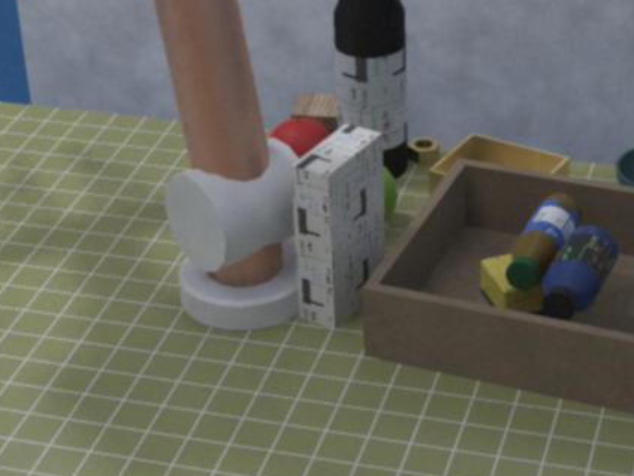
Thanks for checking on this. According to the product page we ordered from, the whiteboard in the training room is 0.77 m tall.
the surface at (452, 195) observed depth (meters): 1.68
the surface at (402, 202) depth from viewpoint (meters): 1.8
